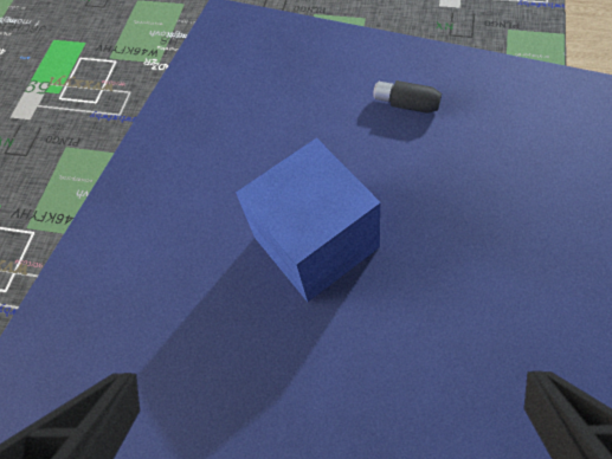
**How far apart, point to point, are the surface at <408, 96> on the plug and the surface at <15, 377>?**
30 cm.

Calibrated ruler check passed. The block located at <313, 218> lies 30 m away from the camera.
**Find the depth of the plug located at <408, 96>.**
39 cm.

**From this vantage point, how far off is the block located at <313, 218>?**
That 30 m doesn't fit this picture. I'd estimate 30 cm.

